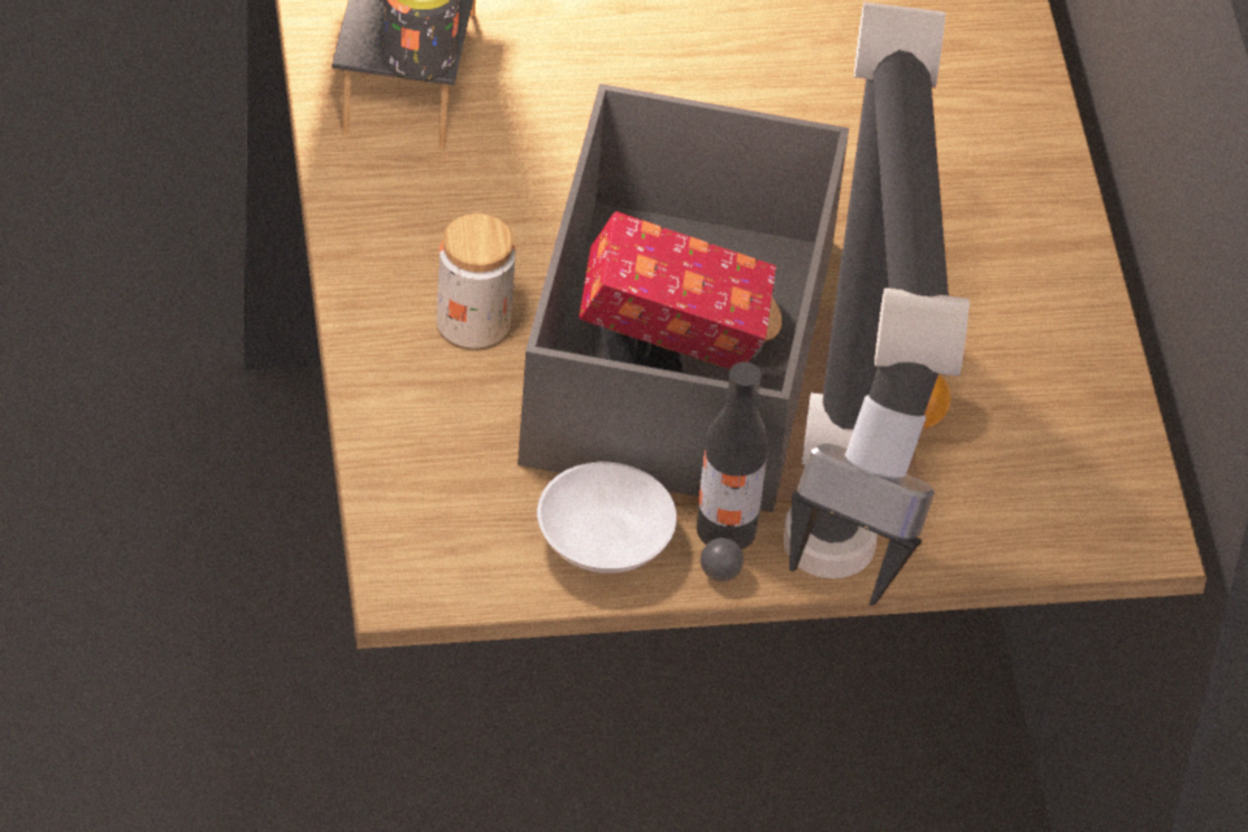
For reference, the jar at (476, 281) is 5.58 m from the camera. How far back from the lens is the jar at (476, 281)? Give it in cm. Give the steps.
Distance from the camera = 558.0 cm (your figure)
Answer: 558.0 cm
